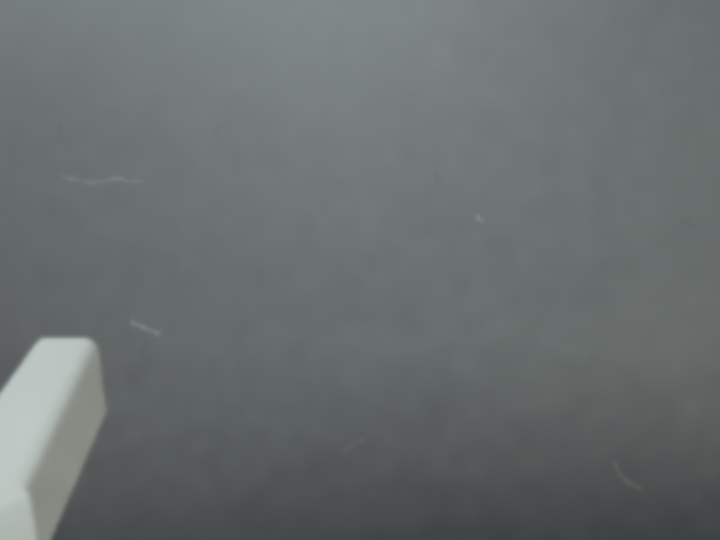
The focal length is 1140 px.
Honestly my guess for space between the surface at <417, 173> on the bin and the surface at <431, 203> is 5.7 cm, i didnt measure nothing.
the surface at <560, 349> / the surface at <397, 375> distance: 3.1 cm
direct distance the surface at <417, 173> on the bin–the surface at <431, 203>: 0.6 cm
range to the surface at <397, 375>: 21.3 cm
